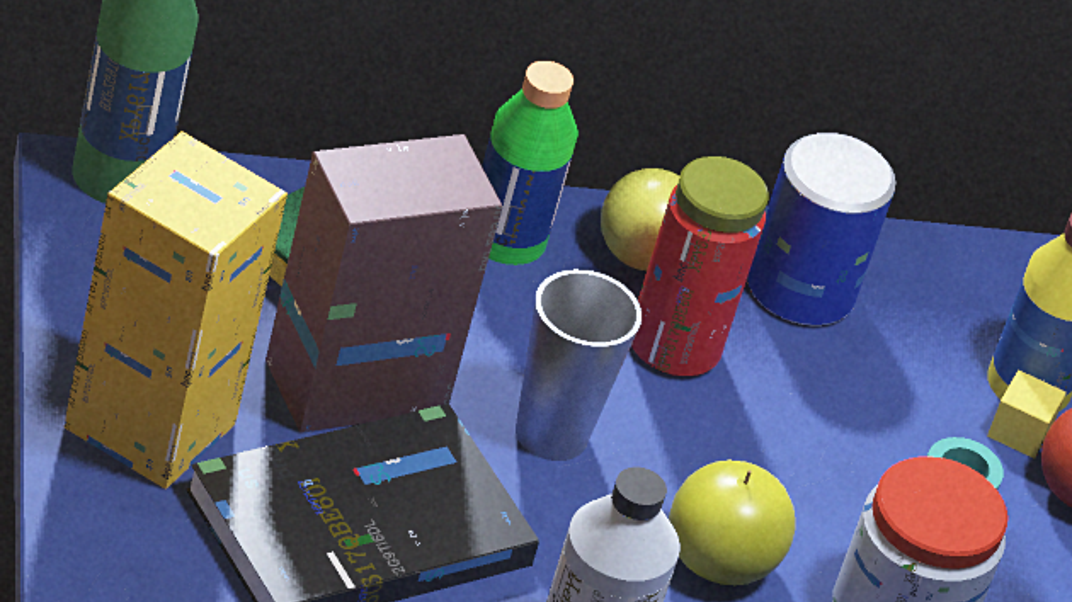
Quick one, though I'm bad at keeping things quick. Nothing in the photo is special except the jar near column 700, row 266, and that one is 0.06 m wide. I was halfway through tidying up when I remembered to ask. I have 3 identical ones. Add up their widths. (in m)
0.18
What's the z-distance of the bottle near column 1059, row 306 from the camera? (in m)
2.94
